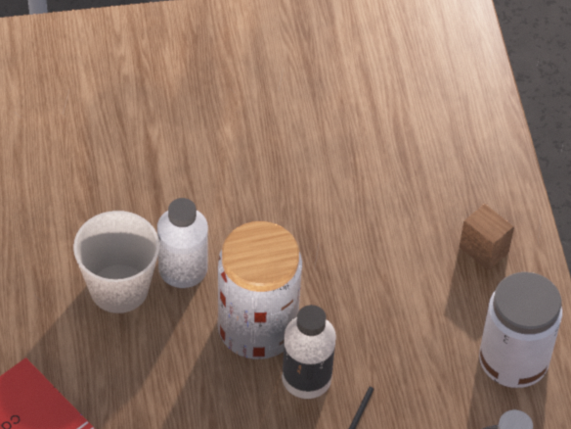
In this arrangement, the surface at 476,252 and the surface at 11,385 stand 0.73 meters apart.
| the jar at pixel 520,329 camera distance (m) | 2.92 |
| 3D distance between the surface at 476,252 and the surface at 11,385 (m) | 0.73 |
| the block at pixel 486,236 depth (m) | 3.12 |
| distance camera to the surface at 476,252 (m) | 3.16 |
